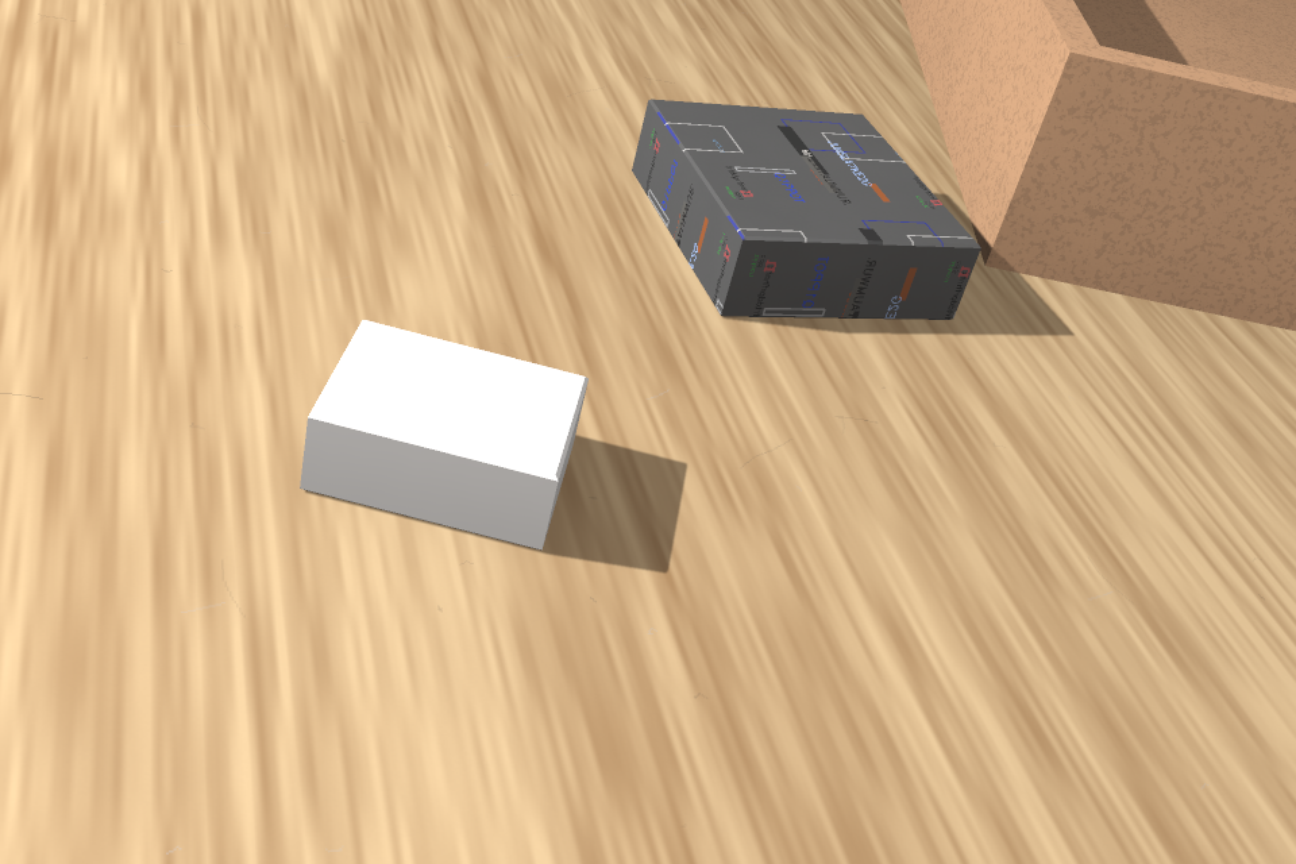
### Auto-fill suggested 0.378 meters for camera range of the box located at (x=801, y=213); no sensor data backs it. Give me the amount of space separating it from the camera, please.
That's 0.443 meters.

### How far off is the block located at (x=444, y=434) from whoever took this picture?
Close to 0.331 meters.

